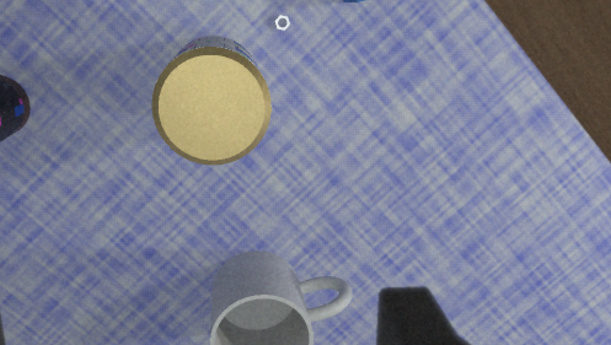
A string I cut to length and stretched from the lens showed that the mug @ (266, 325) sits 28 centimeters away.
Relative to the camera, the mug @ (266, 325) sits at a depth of 28 centimeters.
